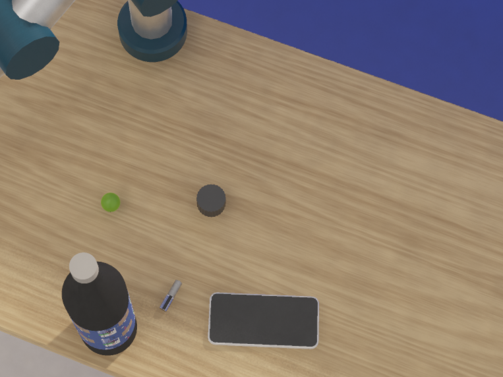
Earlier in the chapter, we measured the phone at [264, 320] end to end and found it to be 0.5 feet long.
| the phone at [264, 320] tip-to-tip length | 0.5 feet |
